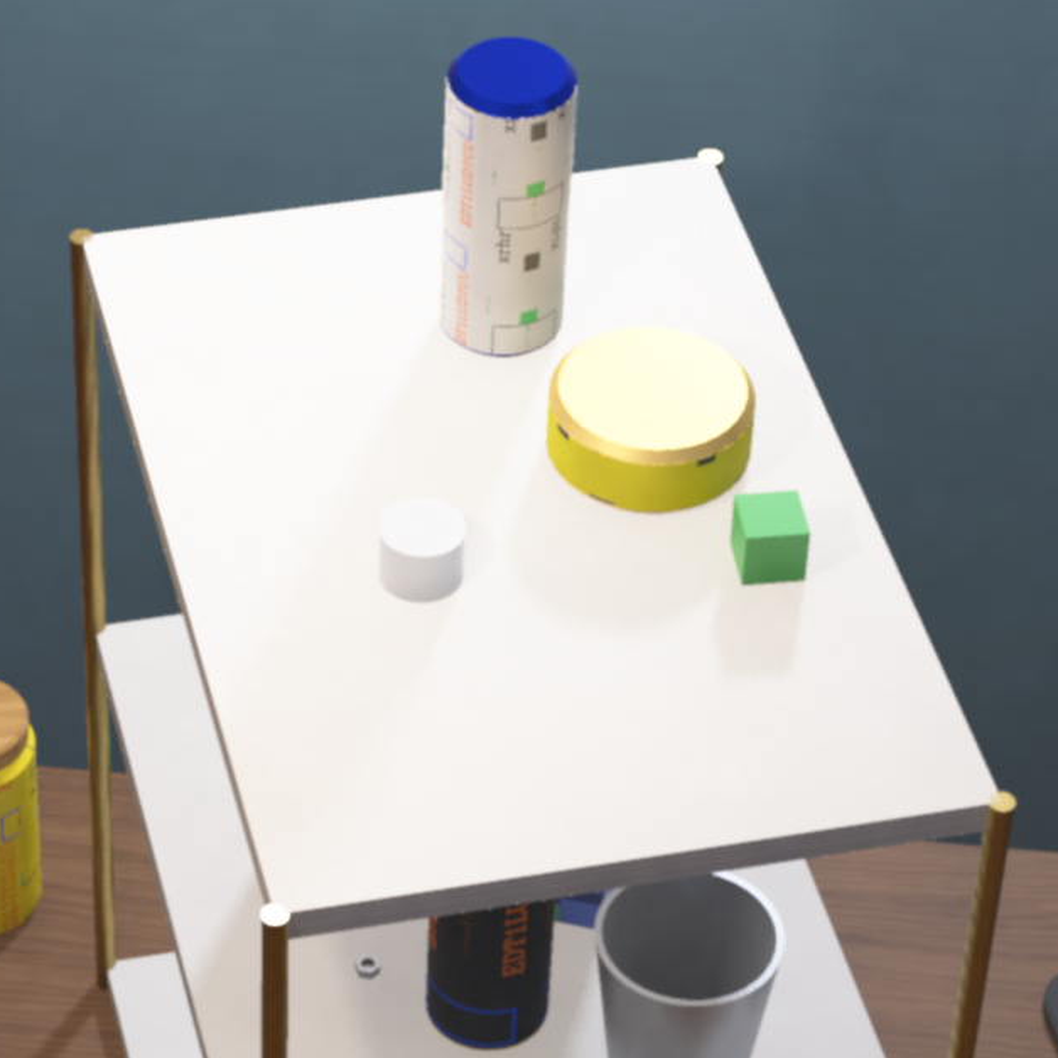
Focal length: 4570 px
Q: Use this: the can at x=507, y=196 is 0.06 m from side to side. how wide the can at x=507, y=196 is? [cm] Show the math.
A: True size ~ 6.0 cm (from the question)
No estimate is needed, so the answer is 6.0 cm.
